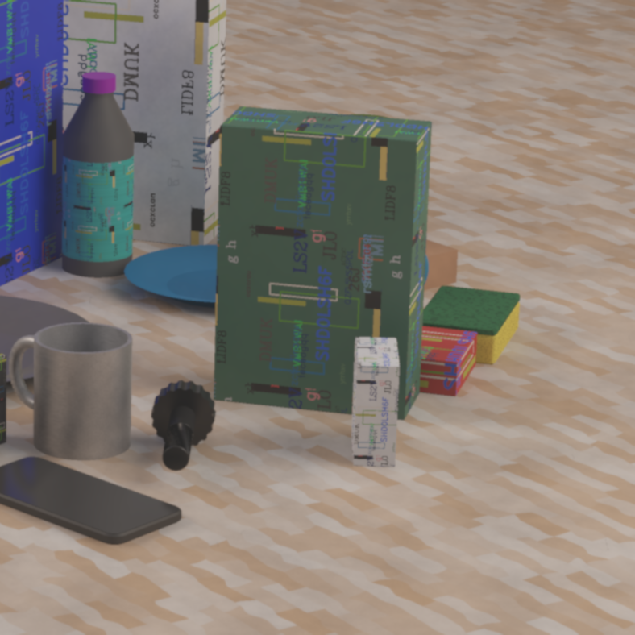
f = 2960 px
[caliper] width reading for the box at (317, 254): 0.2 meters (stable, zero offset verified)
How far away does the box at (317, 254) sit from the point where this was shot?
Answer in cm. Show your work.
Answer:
True size: about 20.0 cm (from the question)
Opposite edges: (217, 258), (425, 268)
Size in the image = sqrt((425 - 217)^2 + (268 - 258)^2) = 208 px
Depth = focal length * true size / size in the image = 2960 * 20.0 / 208 = 284.6 cm
